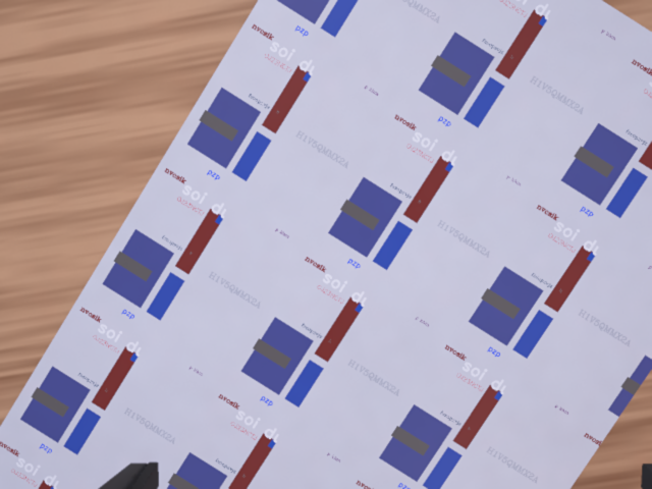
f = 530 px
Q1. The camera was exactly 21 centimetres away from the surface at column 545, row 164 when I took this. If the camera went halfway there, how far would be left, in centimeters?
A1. That comes to 10.5 centimetres.

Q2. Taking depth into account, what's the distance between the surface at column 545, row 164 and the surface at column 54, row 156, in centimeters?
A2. 19.6 centimetres

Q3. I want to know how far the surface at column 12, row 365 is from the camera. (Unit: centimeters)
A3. That's 22 centimetres.

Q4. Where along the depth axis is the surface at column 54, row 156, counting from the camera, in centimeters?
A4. The camera is 21.5 centimetres from the surface at column 54, row 156.

